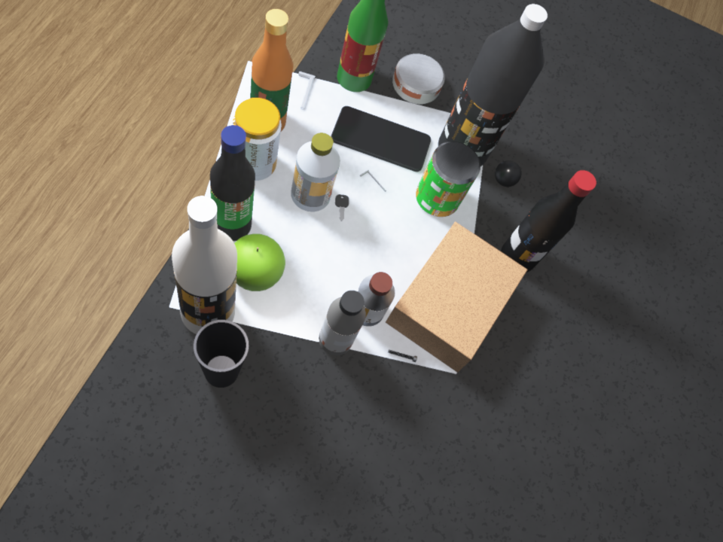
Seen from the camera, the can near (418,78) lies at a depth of 120.5 centimetres.
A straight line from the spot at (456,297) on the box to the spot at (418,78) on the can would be 40.9 centimetres long.
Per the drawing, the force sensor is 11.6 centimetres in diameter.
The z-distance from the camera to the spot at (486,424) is 101.9 centimetres.
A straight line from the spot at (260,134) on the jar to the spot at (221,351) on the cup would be 30.6 centimetres long.
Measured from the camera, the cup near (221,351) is 97.5 centimetres away.
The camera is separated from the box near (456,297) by 101.7 centimetres.
